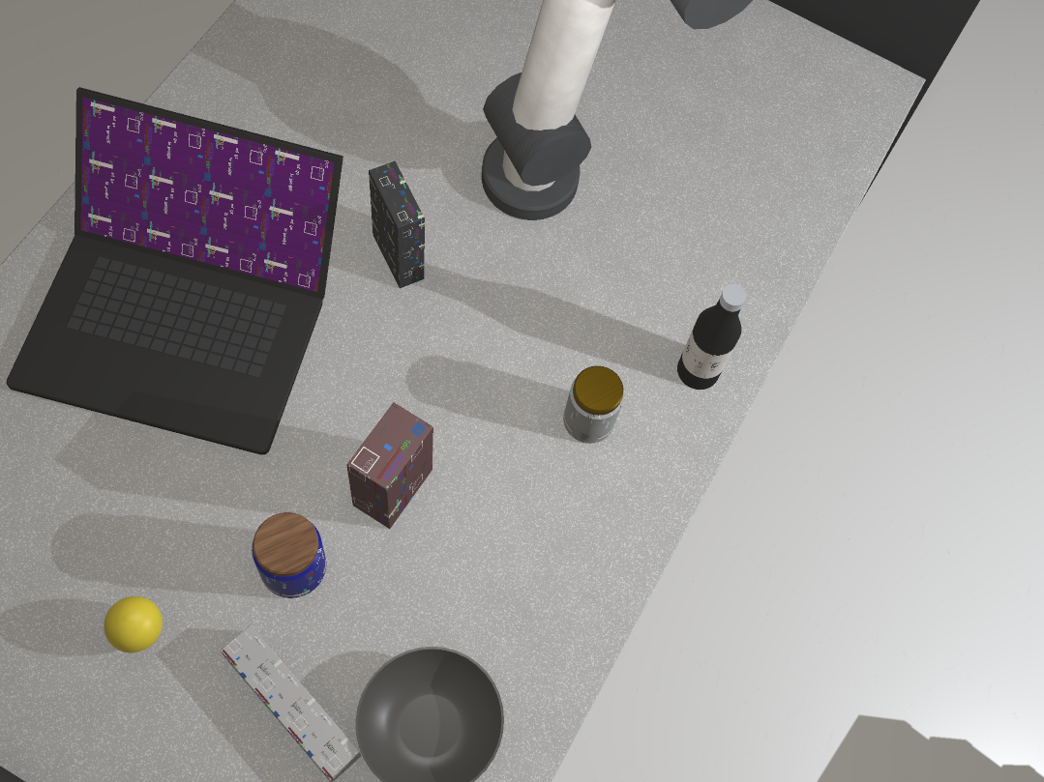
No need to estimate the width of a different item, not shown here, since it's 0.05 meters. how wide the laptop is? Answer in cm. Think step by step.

Distance ≈ 177.9 cm
Edge pixels: (71, 245), (320, 310)
Span in the image = √((320 - 71)² + (310 - 245)²) = 257 px
Focal length ≈ 1310 px
Real span = distance · span in the image / focal length = 177.9 · 257 / 1310 = 34.9 cm
